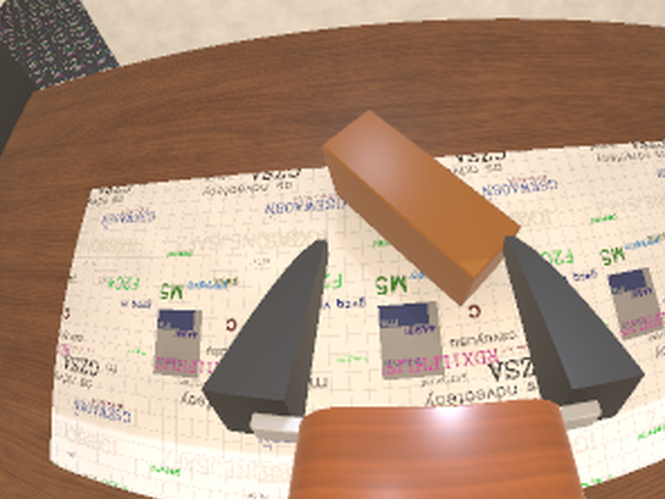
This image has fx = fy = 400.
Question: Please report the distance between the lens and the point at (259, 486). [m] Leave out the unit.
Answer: 0.254

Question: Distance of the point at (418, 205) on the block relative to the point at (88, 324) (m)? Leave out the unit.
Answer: 0.308

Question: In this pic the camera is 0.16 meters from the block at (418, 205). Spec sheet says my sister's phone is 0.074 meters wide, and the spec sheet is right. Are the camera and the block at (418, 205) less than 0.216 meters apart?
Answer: Yes

